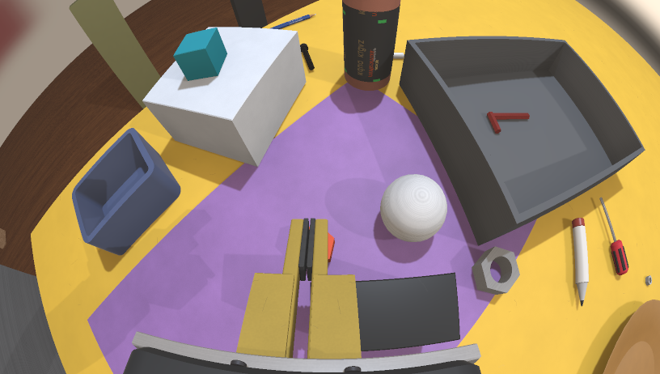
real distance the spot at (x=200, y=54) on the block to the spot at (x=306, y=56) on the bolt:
171 mm
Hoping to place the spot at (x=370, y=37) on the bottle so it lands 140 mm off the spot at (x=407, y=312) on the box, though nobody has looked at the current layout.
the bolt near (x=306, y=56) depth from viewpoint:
343 mm
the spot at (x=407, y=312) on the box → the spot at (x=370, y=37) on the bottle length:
247 mm
